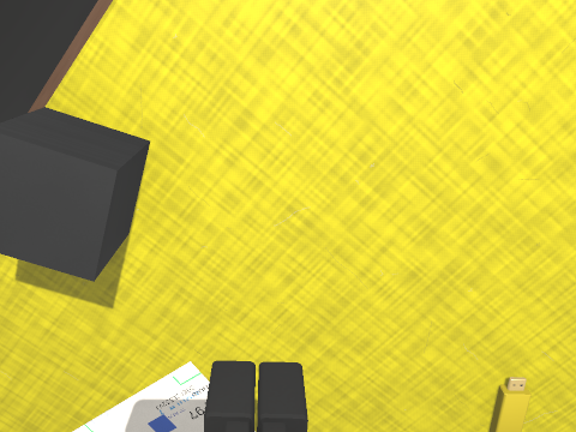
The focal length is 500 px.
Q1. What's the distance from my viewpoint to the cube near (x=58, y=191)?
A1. 17.6 centimetres

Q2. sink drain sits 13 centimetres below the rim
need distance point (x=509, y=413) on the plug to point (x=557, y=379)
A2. 3 centimetres

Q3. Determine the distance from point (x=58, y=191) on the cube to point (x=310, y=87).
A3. 10.8 centimetres

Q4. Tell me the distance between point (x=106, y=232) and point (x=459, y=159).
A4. 15.1 centimetres

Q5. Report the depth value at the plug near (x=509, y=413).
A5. 26.3 centimetres

